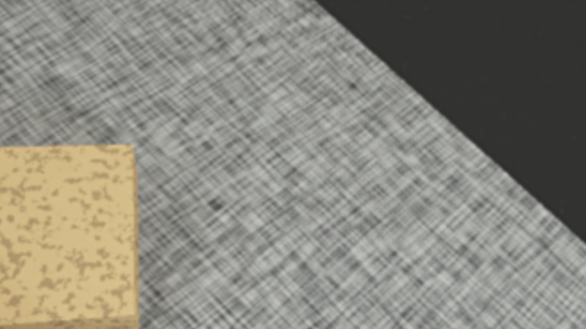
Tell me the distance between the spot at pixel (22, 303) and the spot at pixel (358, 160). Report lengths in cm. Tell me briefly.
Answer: Roughly 21 centimeters in a straight line.
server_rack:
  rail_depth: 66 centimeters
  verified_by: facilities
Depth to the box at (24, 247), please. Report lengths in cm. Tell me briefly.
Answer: About 39 centimeters.
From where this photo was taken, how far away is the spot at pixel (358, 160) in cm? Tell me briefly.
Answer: Roughly 47 centimeters.
